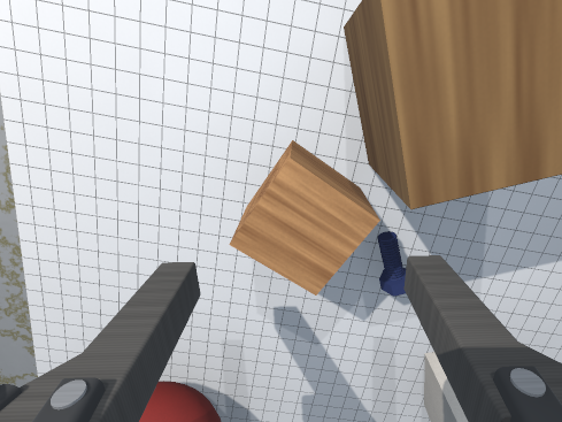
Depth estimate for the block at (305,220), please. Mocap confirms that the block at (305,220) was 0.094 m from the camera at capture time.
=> 0.094 m
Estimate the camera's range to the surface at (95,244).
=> about 0.141 m
